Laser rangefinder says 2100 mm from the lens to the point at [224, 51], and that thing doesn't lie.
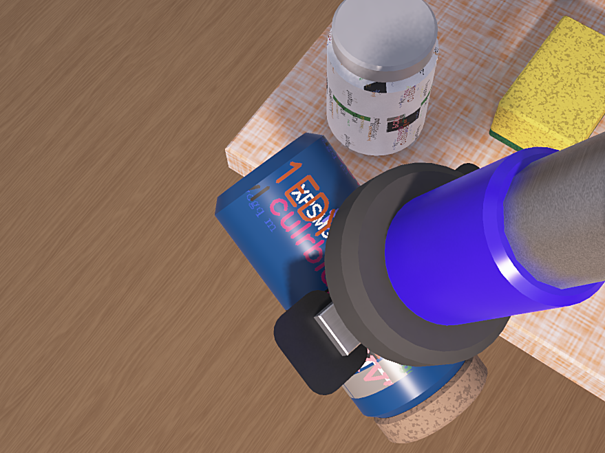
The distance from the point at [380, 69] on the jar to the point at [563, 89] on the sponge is 172 mm.
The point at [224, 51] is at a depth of 2100 mm.
